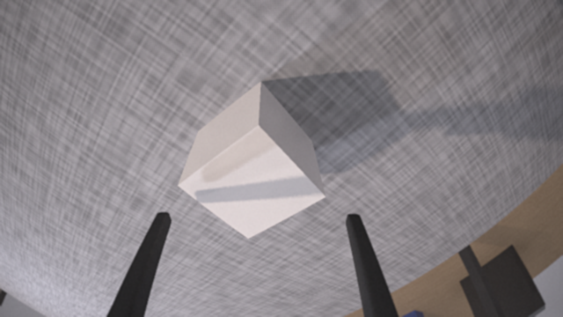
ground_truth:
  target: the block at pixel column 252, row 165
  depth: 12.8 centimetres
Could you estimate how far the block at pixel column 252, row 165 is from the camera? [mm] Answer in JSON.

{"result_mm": 128}

